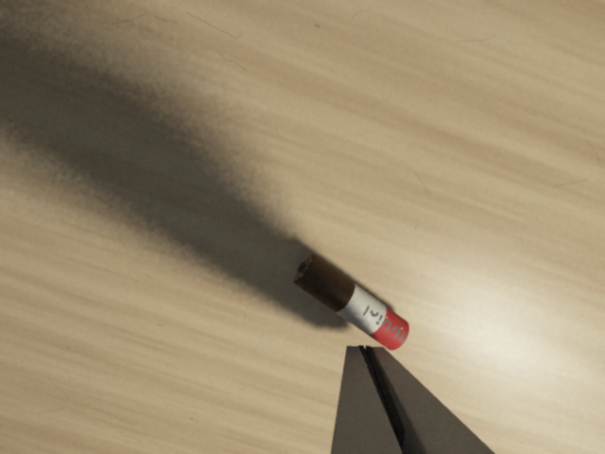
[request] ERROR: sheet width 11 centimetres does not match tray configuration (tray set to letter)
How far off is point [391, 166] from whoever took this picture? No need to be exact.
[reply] 11 centimetres
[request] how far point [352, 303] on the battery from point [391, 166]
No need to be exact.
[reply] 6 centimetres
